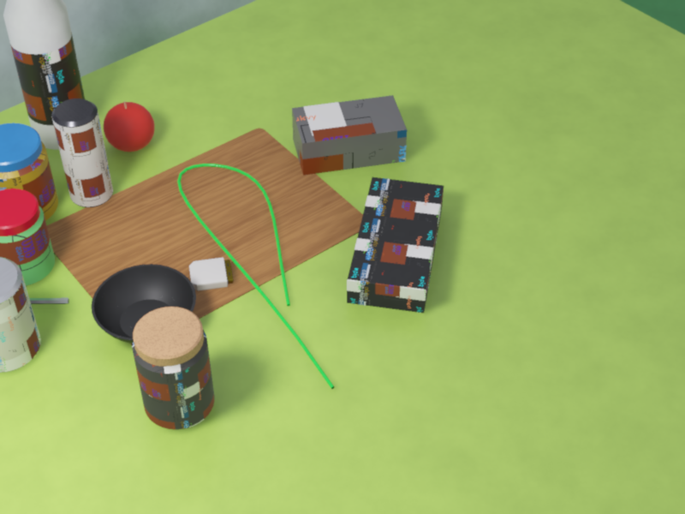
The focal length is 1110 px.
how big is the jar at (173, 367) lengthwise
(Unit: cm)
My estimate is 13 centimetres.

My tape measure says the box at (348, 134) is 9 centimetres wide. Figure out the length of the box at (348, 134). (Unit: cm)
15 centimetres.

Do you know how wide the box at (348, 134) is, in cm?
9 centimetres wide.

